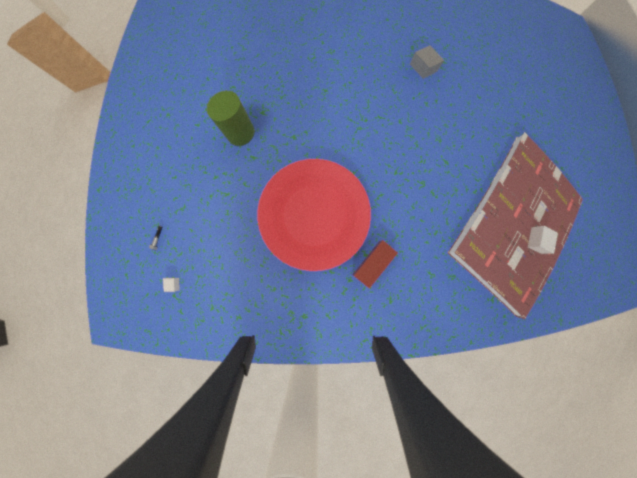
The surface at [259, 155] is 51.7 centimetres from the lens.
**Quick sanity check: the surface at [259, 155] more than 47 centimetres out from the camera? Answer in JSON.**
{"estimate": true}

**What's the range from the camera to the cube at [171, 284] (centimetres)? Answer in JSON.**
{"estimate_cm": 48.2}

